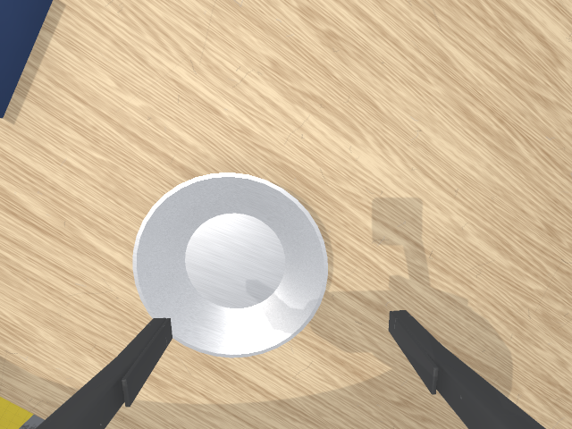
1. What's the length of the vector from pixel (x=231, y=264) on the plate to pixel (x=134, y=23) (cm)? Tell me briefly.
~20 centimetres
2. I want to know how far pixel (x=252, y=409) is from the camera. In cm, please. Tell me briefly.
Around 25.5 centimetres.
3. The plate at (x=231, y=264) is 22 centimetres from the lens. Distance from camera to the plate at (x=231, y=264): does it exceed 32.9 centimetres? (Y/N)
N
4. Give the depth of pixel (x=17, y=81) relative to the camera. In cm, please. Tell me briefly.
19.6 centimetres from the camera.
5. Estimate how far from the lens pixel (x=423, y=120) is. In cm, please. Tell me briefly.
Depth: 20.5 centimetres.
